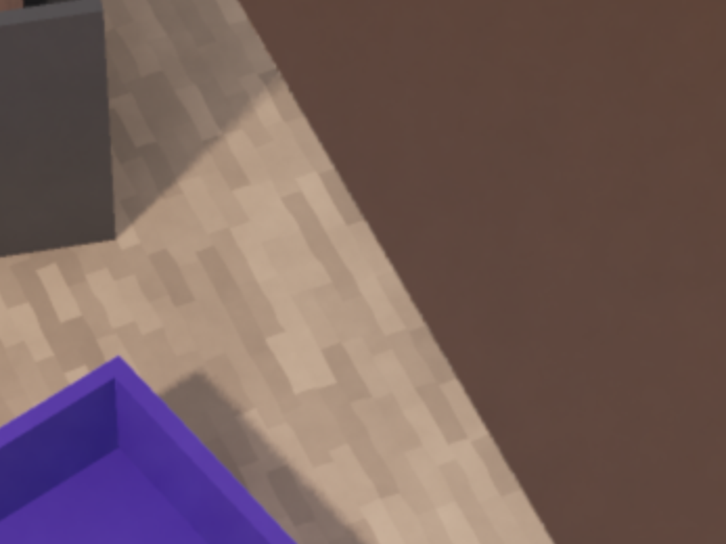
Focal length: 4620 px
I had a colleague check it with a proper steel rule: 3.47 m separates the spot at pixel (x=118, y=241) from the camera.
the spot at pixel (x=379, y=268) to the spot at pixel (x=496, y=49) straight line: 1.32 m
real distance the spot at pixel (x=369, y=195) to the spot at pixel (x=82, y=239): 1.19 m
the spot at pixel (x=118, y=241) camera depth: 3.47 m
